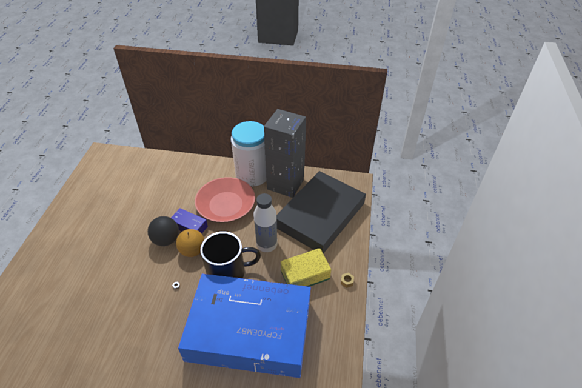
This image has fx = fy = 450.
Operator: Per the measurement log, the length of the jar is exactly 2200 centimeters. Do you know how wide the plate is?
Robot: It measures about 14.1 centimeters.
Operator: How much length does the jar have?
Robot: I think there's been a mix-up: it looks like 15.6 centimeters, not 2200 centimeters.
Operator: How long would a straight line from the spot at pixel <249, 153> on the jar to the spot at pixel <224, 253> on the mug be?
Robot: 23.8 centimeters or so.
